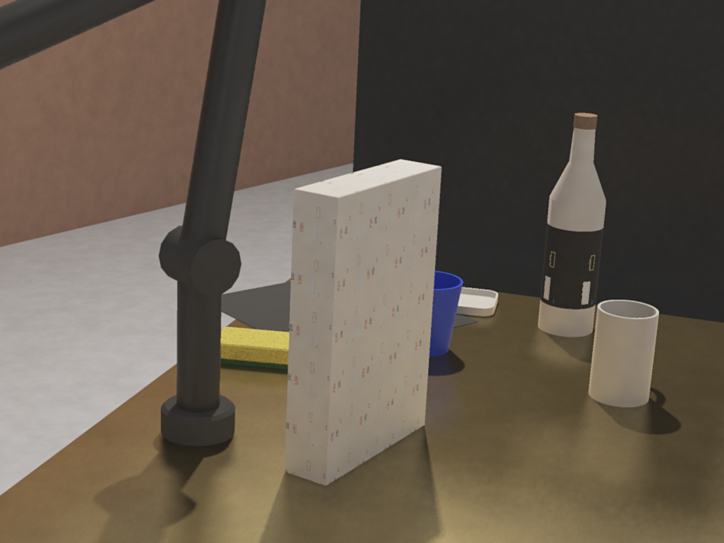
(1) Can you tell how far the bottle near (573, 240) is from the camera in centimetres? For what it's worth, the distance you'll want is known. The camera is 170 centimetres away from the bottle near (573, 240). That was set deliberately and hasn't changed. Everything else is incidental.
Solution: 170
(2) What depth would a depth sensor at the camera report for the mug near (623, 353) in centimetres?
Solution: 149
